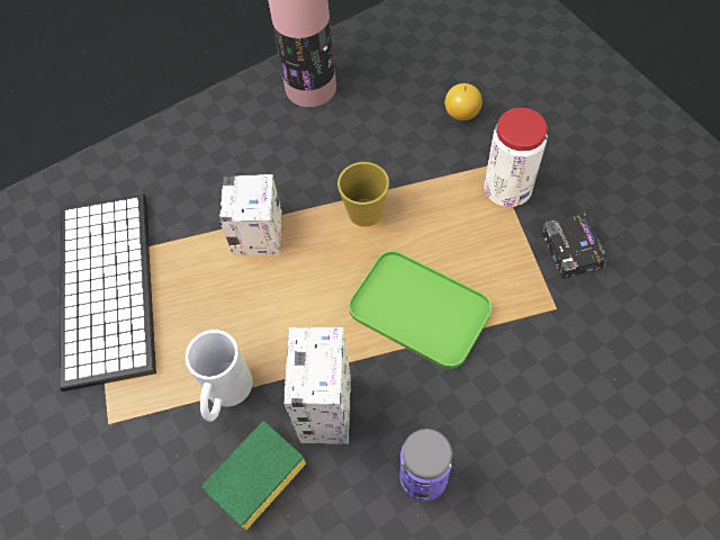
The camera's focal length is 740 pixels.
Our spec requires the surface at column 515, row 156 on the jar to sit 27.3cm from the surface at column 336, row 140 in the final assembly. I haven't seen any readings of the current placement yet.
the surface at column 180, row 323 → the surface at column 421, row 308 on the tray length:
34.6cm
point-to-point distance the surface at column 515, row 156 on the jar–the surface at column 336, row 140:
32.3cm
